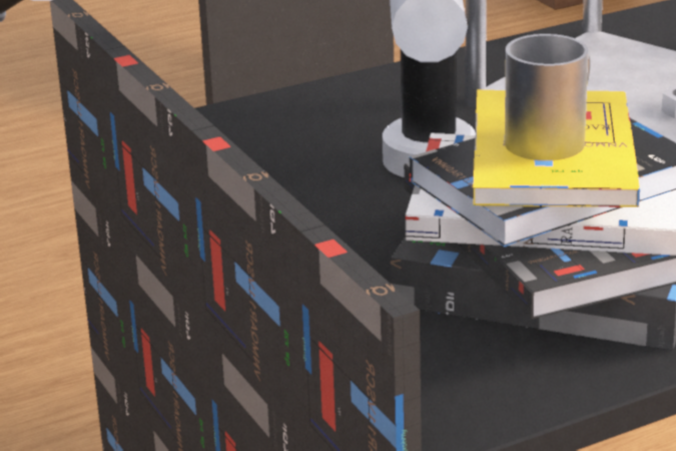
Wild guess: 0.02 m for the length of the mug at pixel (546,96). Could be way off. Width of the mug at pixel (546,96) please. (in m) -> 0.07 m.
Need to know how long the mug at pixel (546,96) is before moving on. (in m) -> 0.11 m.
